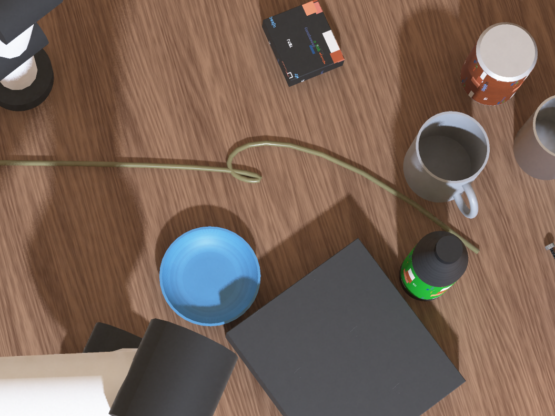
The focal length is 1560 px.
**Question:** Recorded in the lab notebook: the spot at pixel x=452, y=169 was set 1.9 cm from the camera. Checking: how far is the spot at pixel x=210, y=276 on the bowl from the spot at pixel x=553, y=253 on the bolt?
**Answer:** 0.4 m.

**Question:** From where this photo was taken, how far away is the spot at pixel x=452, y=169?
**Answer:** Roughly 1.9 m. The 1.9 cm figure must have the wrong number or unit.

